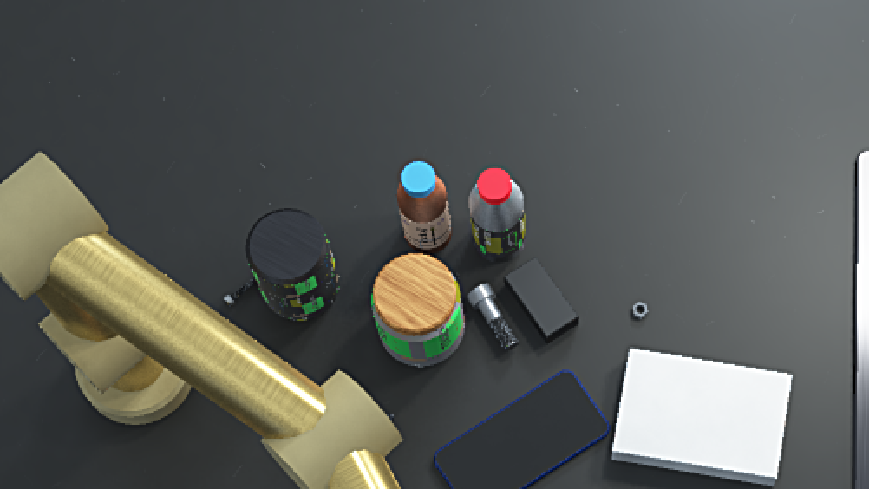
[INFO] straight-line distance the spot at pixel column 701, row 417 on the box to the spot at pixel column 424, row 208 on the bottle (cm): 32
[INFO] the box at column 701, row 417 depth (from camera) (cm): 190
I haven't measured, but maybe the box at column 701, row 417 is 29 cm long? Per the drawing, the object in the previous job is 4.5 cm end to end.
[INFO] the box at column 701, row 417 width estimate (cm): 10
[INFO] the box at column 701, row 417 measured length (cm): 15
